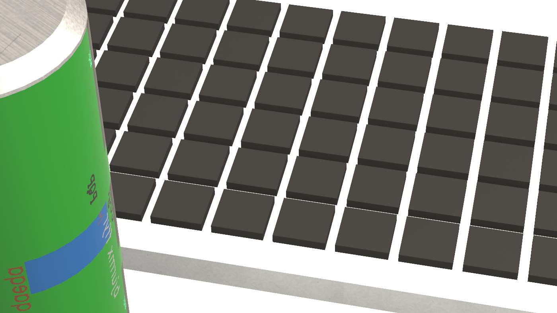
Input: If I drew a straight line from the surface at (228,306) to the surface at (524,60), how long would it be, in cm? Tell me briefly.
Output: Approximately 13.7 cm.
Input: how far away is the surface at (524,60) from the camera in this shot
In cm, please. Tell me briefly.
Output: Looks like 46.4 cm.
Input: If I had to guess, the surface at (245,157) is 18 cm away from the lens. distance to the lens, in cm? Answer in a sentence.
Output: That's 43.2 cm.
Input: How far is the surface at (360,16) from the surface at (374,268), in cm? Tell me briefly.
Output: About 11.6 cm.
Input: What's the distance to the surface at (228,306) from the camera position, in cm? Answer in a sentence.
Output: The depth is 41 cm.
